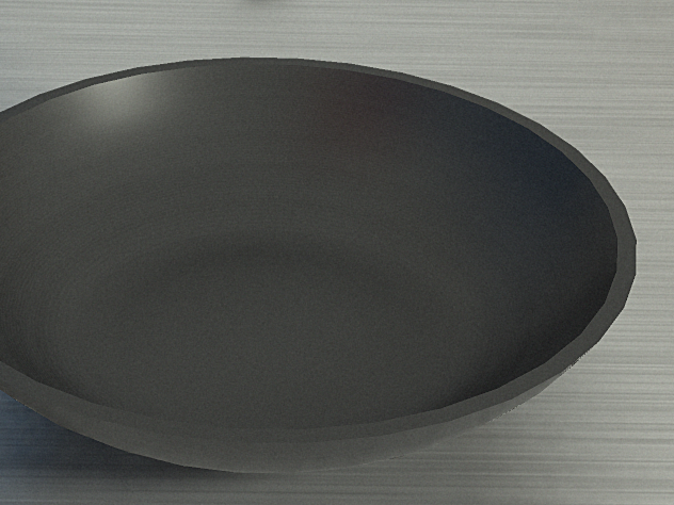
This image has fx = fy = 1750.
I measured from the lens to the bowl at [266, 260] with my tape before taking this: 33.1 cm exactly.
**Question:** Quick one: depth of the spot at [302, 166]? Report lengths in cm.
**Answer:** 34.7

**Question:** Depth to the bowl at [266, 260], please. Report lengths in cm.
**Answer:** 33.1

